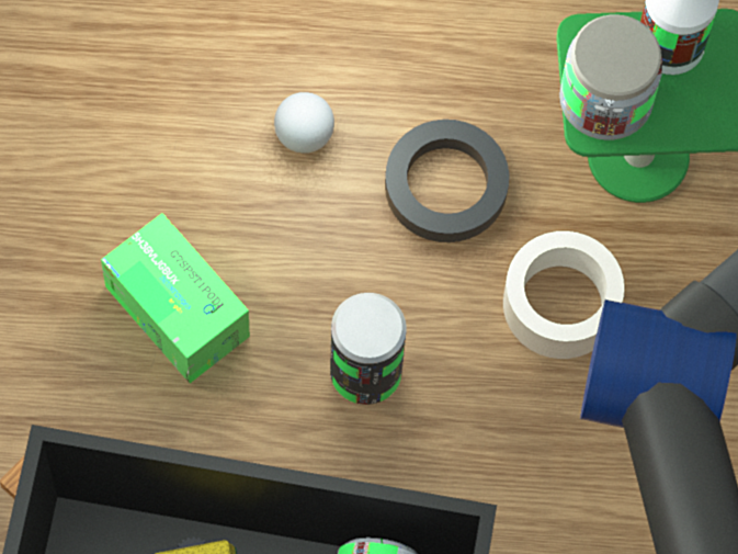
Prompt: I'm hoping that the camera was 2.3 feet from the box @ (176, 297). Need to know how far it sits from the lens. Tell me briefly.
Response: Looks like 8.6 feet.

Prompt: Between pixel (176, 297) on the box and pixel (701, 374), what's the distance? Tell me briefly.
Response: roughly 1.8 feet

